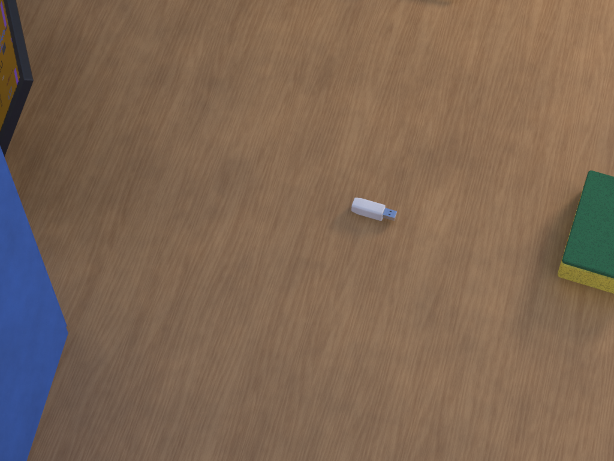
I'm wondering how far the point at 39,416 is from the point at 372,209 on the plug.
35.9 centimeters or so.
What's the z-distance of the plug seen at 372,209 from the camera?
119.8 centimeters.
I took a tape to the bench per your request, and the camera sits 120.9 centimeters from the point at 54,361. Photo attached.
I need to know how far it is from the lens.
The camera is 120.9 centimeters from the point at 54,361.
